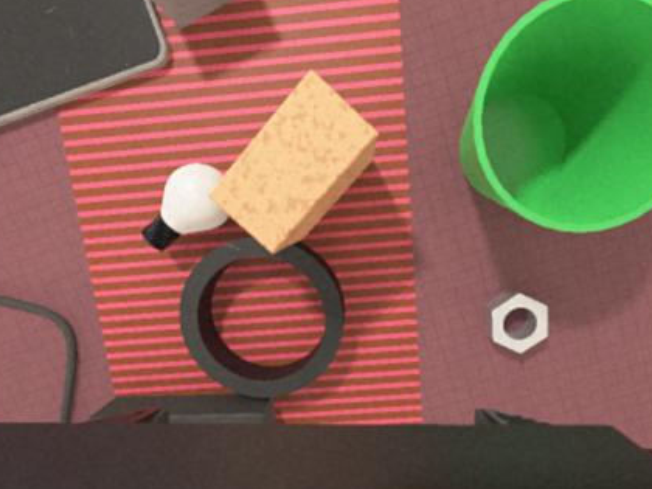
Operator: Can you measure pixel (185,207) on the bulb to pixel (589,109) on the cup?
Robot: 21.8 centimetres
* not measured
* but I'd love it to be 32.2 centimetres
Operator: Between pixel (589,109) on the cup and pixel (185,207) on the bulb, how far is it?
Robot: 21.8 centimetres
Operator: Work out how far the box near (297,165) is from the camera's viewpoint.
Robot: 16.8 centimetres
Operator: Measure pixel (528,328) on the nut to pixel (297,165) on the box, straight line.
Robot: 17.6 centimetres
